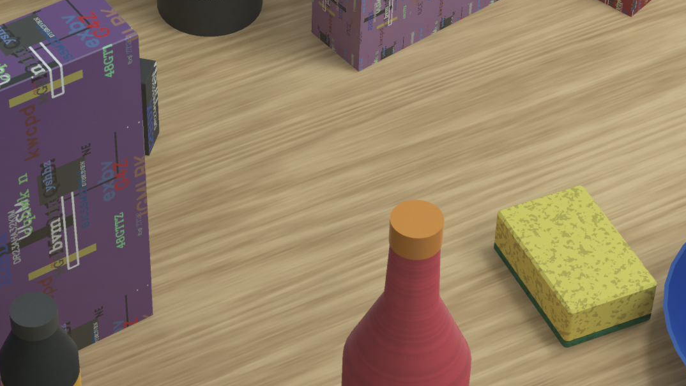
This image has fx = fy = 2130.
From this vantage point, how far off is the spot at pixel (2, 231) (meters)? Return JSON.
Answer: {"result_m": 1.38}
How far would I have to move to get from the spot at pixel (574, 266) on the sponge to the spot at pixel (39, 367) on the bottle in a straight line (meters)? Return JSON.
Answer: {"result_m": 0.4}
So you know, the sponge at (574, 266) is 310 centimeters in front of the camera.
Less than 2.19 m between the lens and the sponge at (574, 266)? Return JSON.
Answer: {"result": false}
